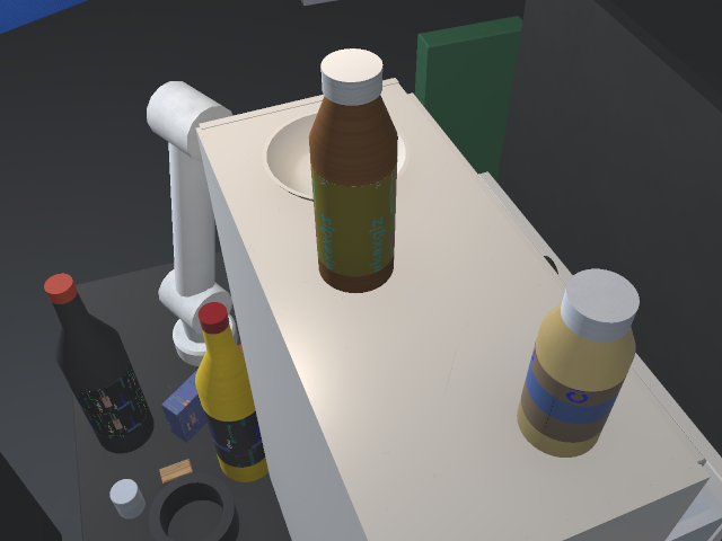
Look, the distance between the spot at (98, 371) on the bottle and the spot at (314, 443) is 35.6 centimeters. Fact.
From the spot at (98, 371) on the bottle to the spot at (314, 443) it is 35.6 centimeters.
